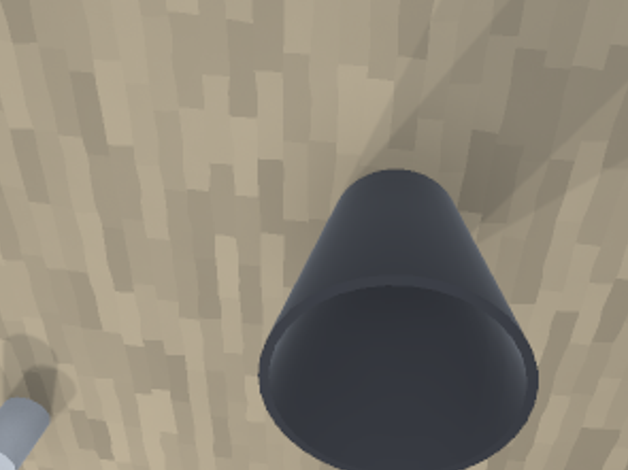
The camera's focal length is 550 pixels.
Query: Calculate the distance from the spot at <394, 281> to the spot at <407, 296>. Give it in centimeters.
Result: 10
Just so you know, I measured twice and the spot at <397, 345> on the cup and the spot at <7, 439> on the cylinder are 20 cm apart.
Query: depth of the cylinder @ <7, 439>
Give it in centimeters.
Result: 26.5
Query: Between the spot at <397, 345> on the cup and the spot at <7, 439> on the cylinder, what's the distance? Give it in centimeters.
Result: 20
